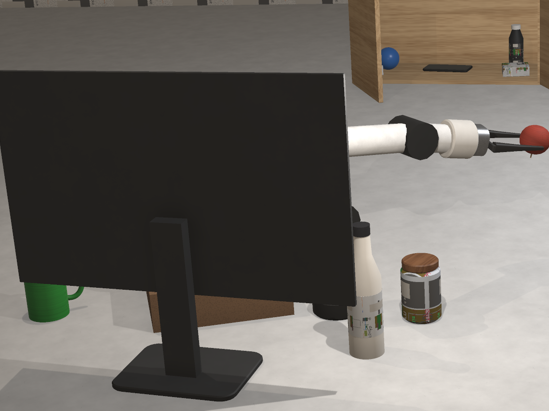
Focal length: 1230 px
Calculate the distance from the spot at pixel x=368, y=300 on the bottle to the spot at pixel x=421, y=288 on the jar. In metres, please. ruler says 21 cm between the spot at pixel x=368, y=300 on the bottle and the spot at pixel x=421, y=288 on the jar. The answer is 0.21 meters.
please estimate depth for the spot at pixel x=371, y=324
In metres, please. 2.66 meters from the camera.
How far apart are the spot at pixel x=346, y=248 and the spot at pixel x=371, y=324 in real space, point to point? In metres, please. I get 0.28 meters.
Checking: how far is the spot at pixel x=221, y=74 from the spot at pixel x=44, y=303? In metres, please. 0.88 meters
